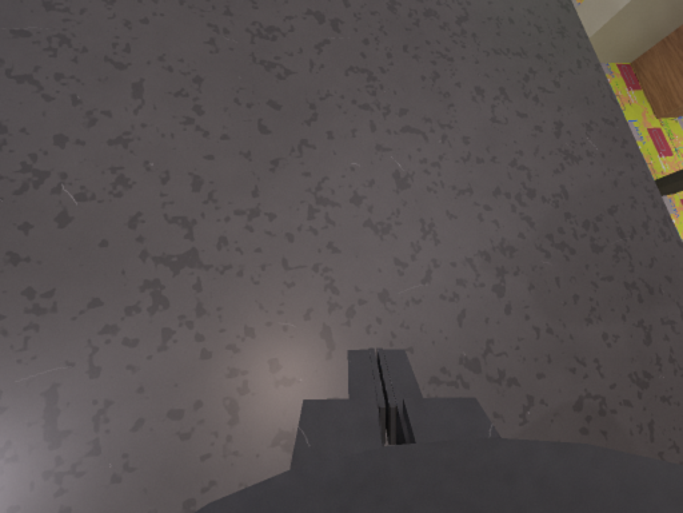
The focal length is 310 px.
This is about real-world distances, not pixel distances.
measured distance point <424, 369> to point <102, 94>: 11.5 in
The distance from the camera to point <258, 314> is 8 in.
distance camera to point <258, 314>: 8 in
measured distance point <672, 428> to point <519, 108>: 12.1 in
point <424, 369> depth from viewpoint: 8.7 in
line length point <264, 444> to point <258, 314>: 3 in
